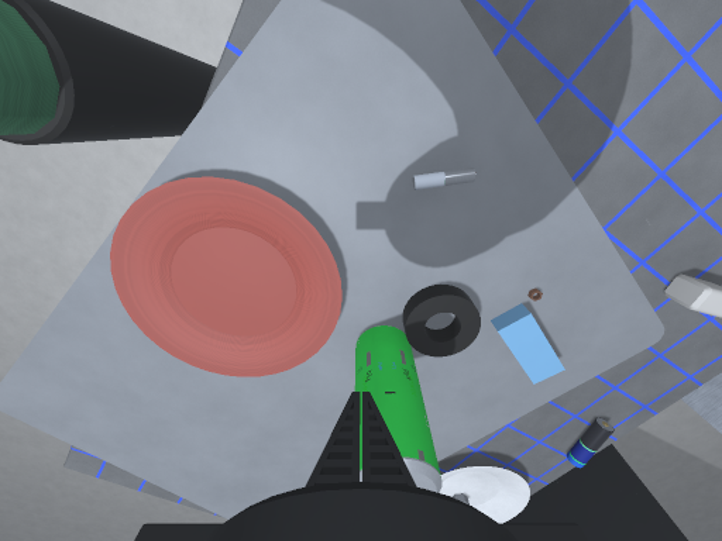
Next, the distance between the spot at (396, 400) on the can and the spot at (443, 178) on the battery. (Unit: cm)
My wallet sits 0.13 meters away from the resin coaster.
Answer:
Roughly 16 cm.
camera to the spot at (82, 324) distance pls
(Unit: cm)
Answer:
Roughly 28.7 cm.
